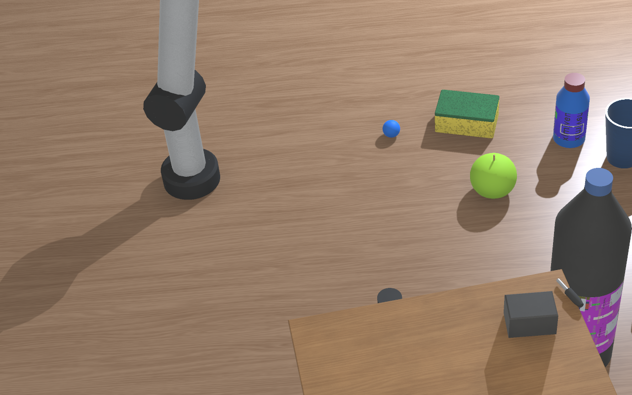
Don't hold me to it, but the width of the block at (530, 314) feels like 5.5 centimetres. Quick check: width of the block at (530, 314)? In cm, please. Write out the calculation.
Distance ≈ 116.6 cm
Opposite edges: (504, 316), (557, 312)
Size in pixels = √((557 - 504)² + (316 - 312)²) = 53 px
Focal length ≈ 1190 px
Real size = distance · size in pixels / focal length = 116.6 · 53 / 1190 = 5.2 cm
